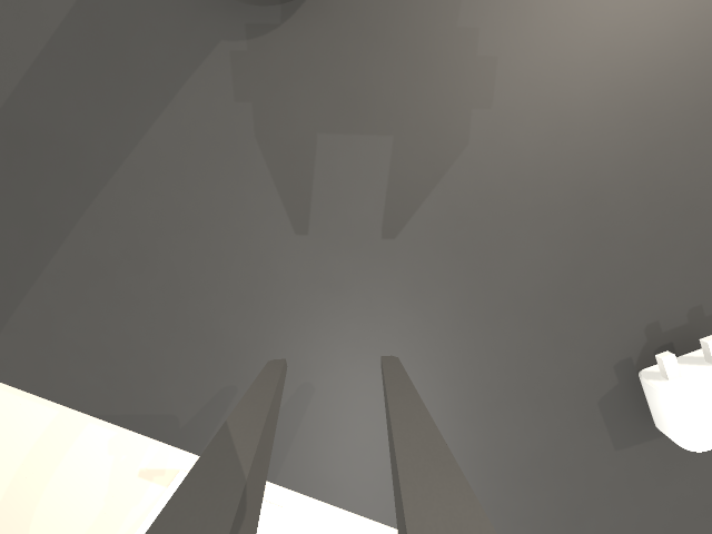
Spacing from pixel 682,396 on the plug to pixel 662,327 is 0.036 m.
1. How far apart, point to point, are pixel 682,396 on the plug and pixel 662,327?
0.036 m
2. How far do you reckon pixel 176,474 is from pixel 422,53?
about 1.965 m
